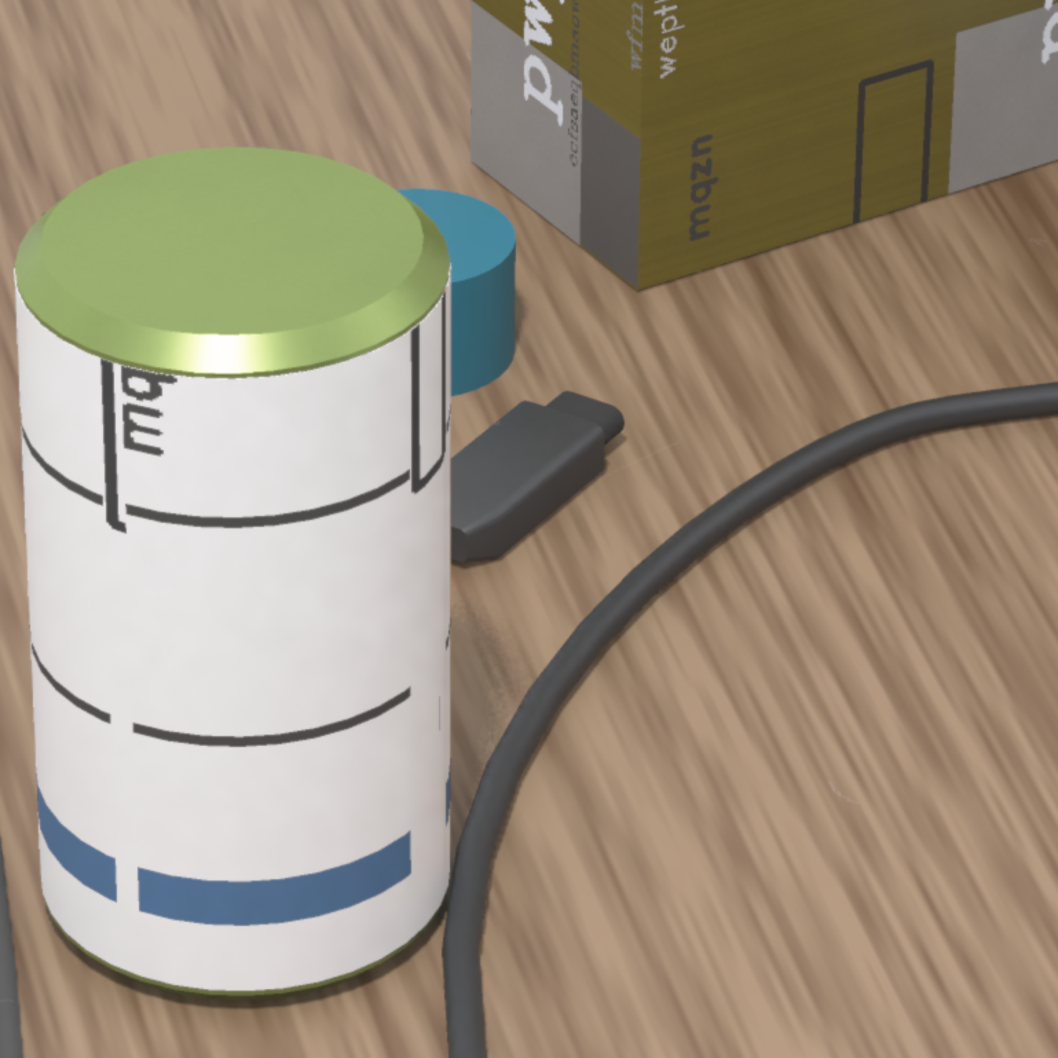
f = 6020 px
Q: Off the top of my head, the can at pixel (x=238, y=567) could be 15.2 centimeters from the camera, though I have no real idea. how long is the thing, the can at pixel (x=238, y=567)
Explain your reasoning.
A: Depth ≈ 93.9 cm
Endpoints: (232, 147), (232, 999)
Apparent size = 999 - 147 = 852 px
Real size = depth · apparent size / focal length = 93.9 · 852 / 6020 = 13.3 cm
